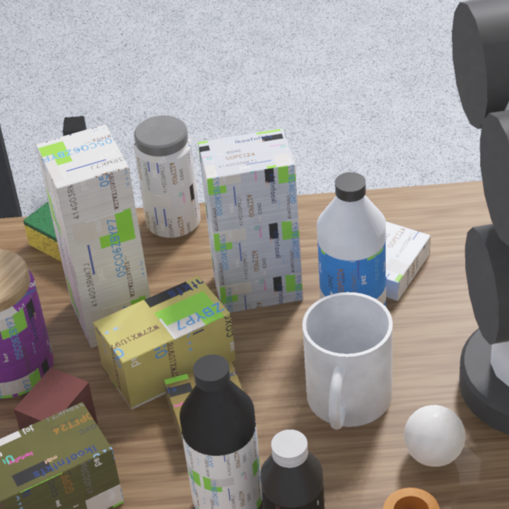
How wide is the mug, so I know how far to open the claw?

~8cm

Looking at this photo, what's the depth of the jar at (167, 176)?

~143cm

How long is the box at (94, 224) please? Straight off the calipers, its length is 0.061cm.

0.061cm can't be right. It looks like about 19cm.

